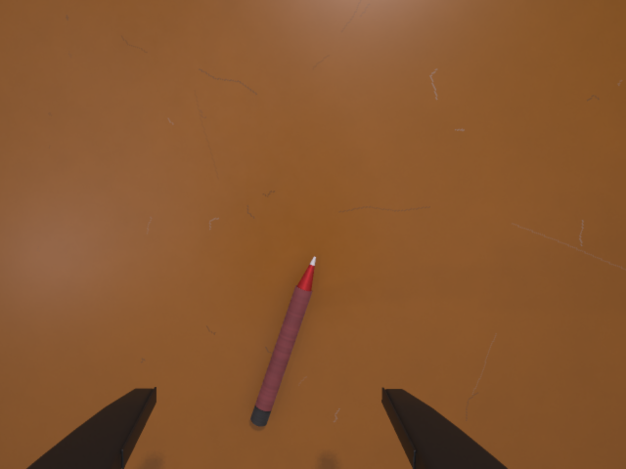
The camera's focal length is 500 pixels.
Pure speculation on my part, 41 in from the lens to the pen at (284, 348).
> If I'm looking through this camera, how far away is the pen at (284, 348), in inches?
10
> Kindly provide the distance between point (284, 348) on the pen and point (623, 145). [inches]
8
